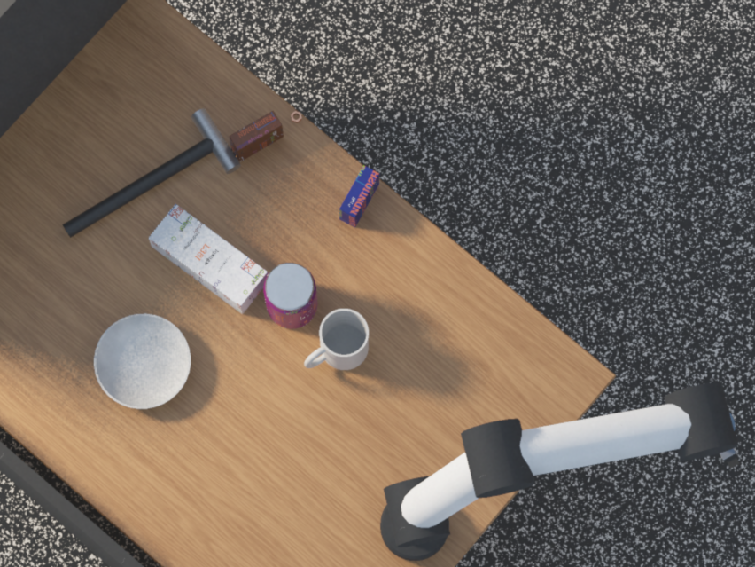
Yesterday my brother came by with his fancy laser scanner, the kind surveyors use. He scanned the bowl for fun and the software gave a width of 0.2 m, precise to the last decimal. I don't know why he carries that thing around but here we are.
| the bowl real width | 0.2 m |
